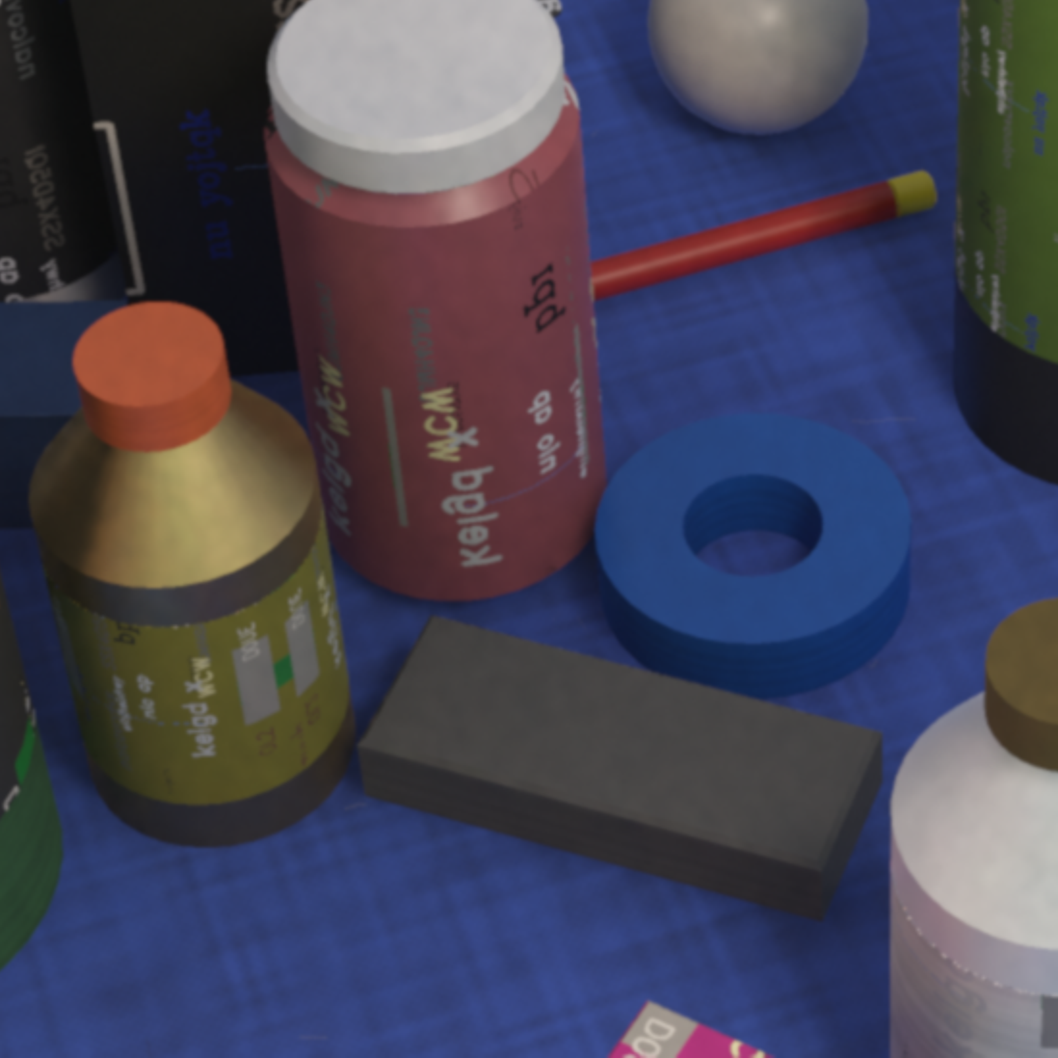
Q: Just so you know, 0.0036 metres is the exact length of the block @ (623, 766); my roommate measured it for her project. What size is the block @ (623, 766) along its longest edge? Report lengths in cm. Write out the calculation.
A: 0.0036 metres can't be right, so I'll go by the picture.
Distance from the camera ~ 80.4 cm
Edge pixels: (383, 697), (861, 829)
Apparent size = sqrt((861 - 383)**2 + (829 - 697)**2) = 496 px
Focal length ~ 3750 px
Actual size = distance from the camera * apparent size / focal length = 80.4 * 496 / 3750 = 10.6 cm
